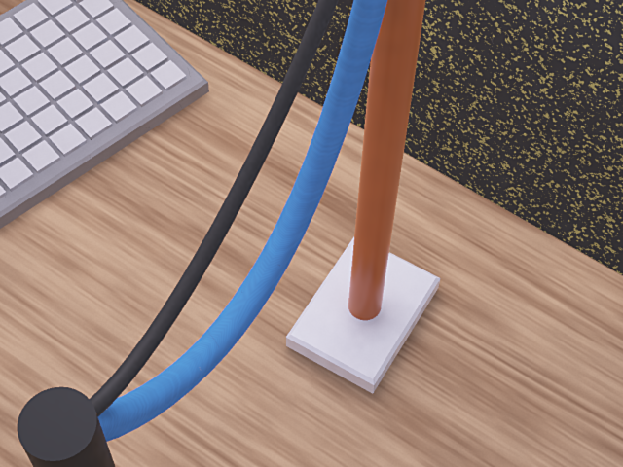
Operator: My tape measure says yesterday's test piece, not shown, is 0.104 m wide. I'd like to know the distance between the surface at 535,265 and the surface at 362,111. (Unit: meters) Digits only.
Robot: 0.408
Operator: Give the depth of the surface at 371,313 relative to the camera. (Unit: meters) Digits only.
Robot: 0.643
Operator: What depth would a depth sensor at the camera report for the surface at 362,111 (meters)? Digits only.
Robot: 1.064
